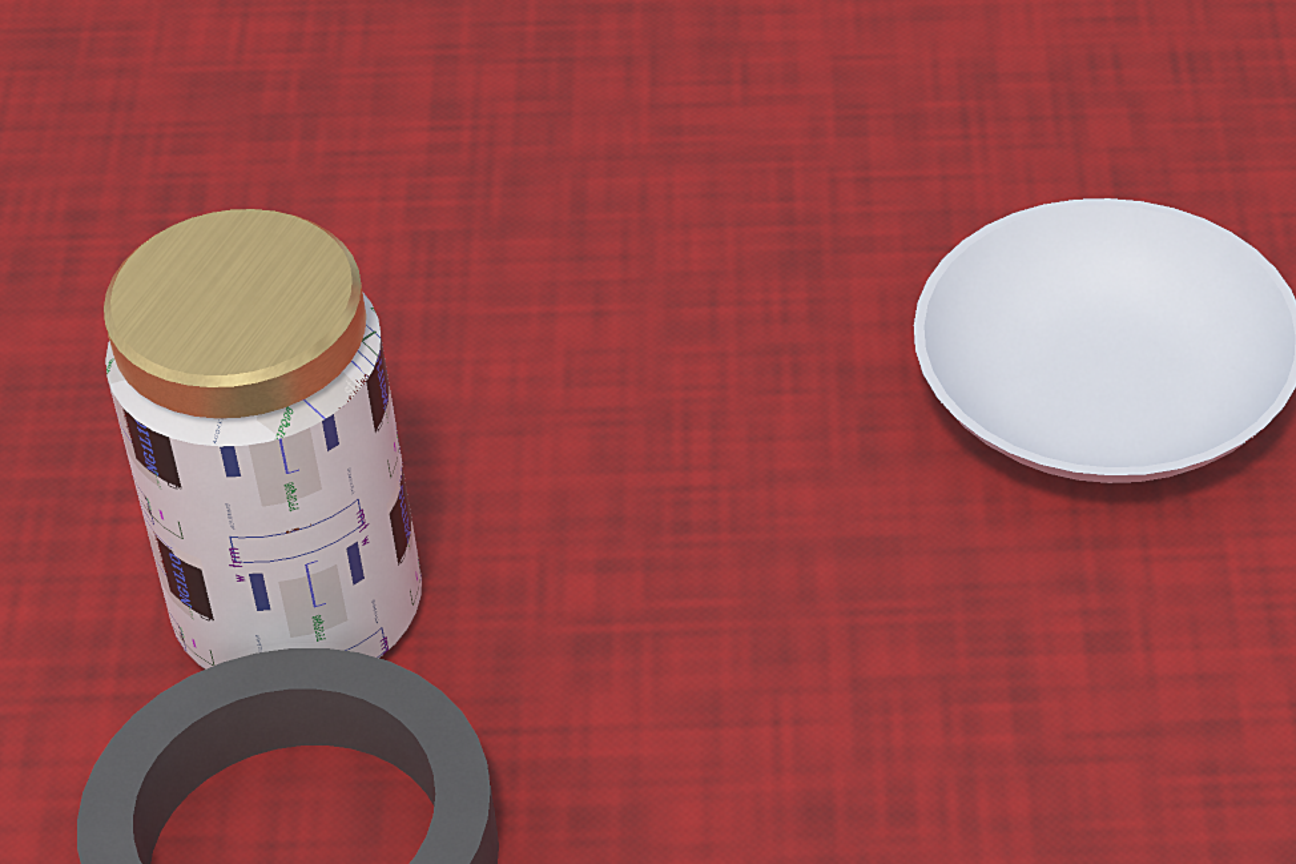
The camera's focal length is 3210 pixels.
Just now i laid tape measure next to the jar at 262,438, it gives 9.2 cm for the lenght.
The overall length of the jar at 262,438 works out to 9.2 cm.
